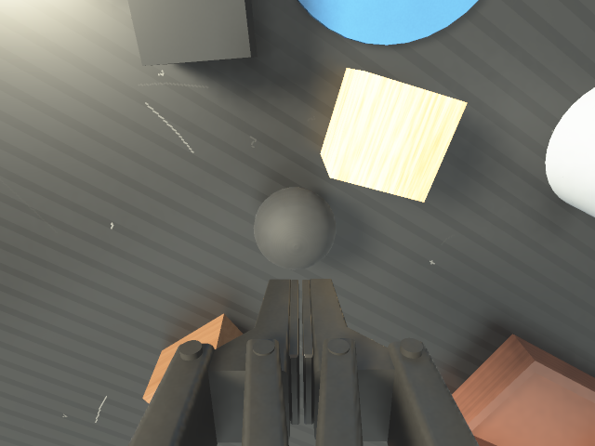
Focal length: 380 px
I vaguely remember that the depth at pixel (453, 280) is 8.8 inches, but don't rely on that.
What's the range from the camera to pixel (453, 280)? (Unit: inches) 8.4 inches
